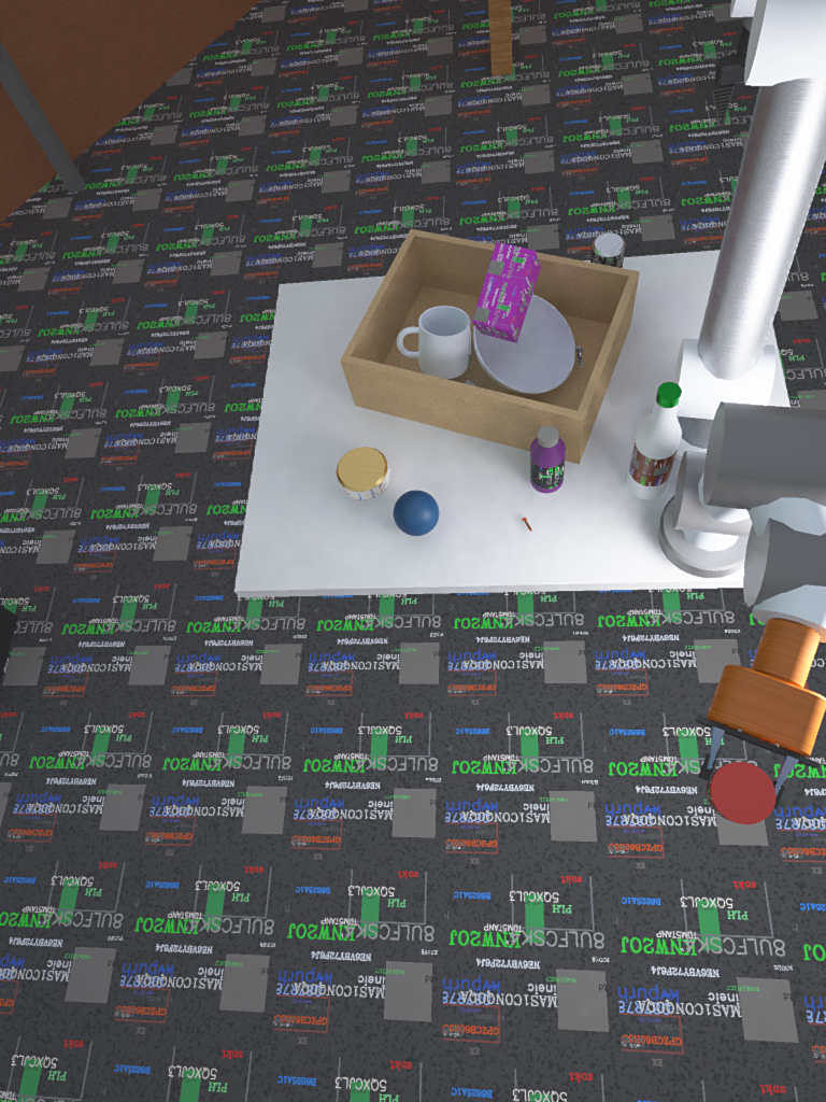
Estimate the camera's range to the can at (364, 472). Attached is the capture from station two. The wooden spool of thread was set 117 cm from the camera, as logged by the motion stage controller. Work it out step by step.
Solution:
Real size: about 8.1 cm
Edges: (339, 481), (387, 465)
Size in pixels = sqrt((387 - 339)^2 + (481 - 465)^2) = 51 px
Focal length: about 780 px
Depth = focal length * real size / size in pixels = 780 * 8.1 / 51 = 123.9 cm
